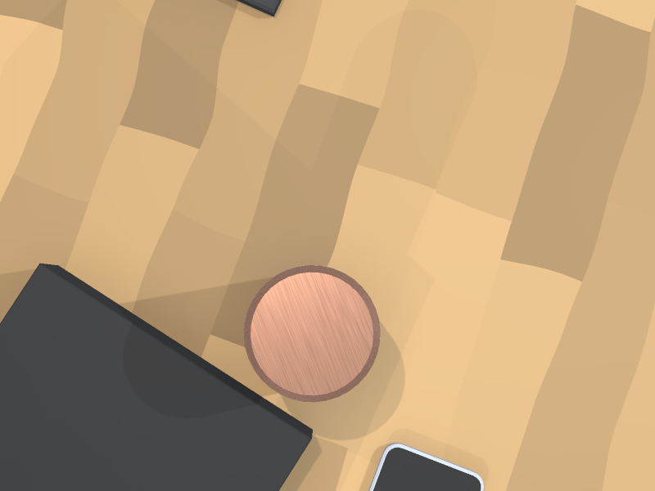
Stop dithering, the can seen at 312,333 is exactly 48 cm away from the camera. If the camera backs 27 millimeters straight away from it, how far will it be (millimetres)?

507 millimeters

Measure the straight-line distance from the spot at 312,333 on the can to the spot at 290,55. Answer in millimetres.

213 millimeters

